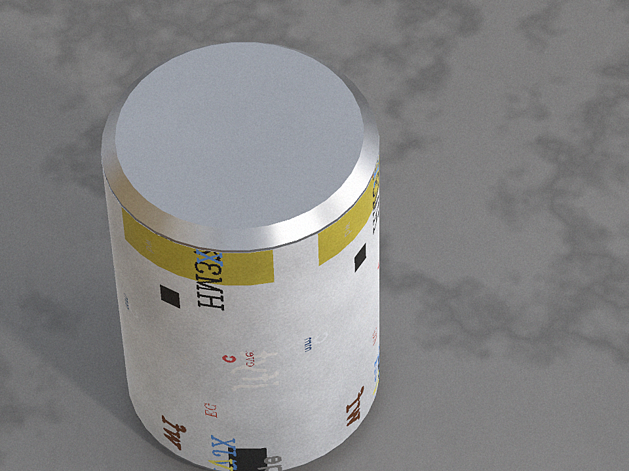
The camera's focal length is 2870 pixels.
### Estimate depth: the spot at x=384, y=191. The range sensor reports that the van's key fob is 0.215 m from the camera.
approx. 0.891 m

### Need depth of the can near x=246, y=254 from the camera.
approx. 0.742 m

